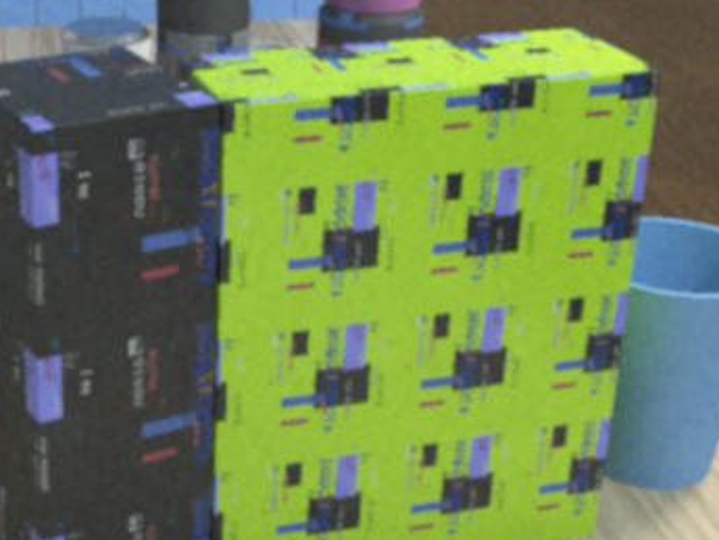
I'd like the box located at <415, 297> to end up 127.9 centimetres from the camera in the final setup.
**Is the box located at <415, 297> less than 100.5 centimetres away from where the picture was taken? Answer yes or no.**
yes

